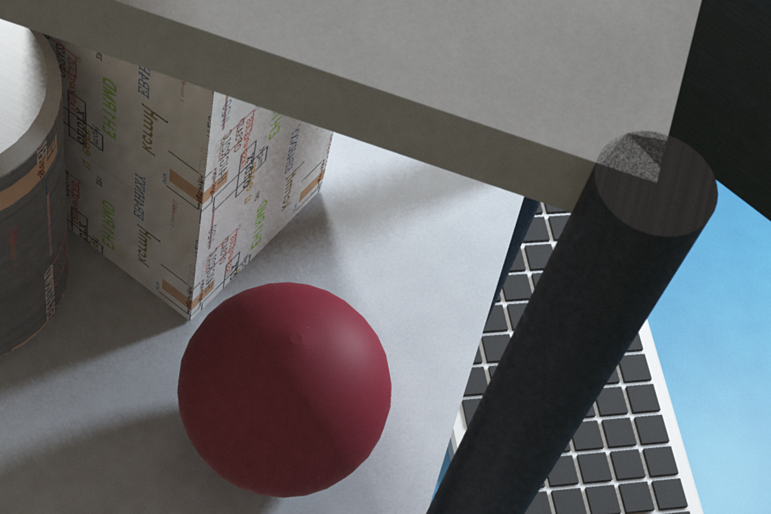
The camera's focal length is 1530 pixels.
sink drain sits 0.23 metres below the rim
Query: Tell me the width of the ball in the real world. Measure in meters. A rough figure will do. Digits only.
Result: 0.06
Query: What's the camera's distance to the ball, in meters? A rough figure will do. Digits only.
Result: 0.44
